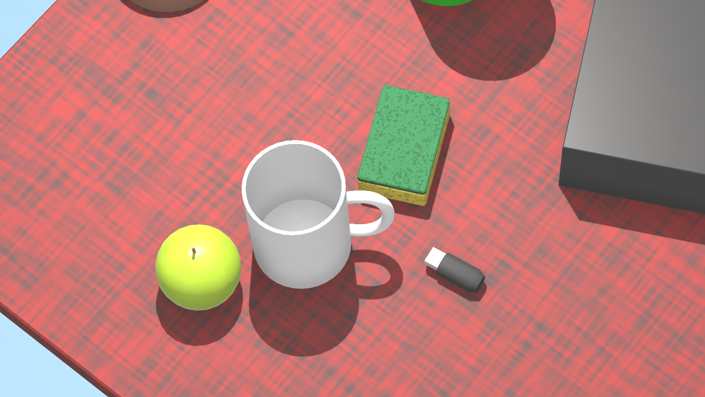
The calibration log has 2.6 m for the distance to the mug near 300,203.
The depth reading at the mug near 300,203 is 2.6 m.
